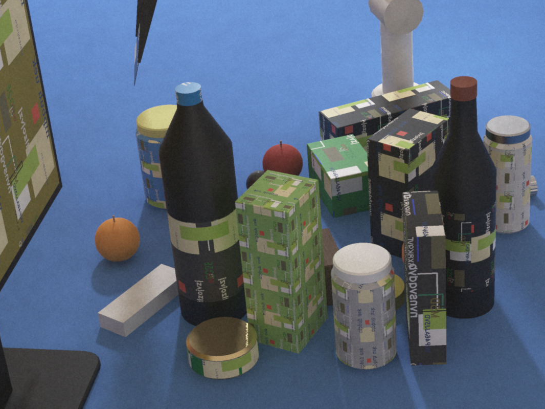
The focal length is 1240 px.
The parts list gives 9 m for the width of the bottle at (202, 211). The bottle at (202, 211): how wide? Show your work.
9 m can't be right, so I'll go by the picture.
Depth ≈ 148.3 cm
Edge pixels: (166, 207), (237, 197)
Size in the image = √((237 - 166)² + (207 - 197)²) = 72 px
Real size = depth · size in the image / focal length = 148.3 · 72 / 1240 = 8.6 cm
